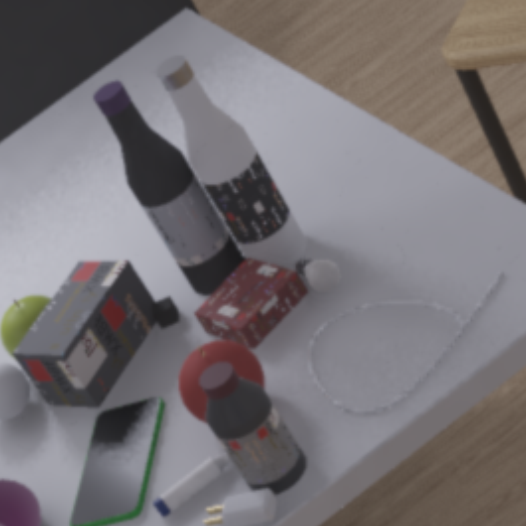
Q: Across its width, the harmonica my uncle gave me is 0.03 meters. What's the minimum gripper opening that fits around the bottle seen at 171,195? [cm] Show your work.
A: Distance ≈ 163.6 cm
Opposite edges: (138, 202), (190, 169)
Size in pixels = √((190 - 138)² + (202 - 169)²) = 62 px
Focal length ≈ 1750 px
True size = distance × size in pixels / focal length = 163.6 × 62 / 1750 = 5.8 cm
